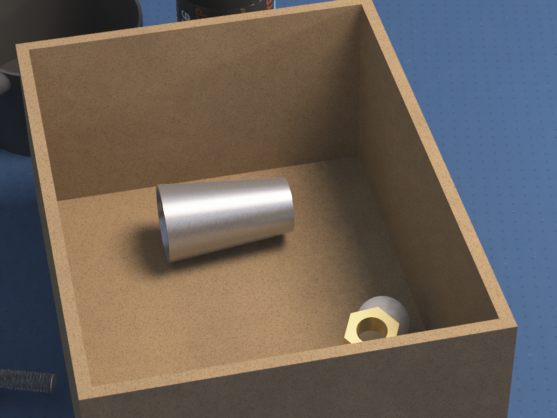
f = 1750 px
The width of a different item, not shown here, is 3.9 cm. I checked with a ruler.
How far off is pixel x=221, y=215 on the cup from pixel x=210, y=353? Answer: Around 12 cm
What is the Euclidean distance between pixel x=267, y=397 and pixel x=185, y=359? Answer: Around 22.7 cm
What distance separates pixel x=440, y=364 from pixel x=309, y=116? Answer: Around 40 cm
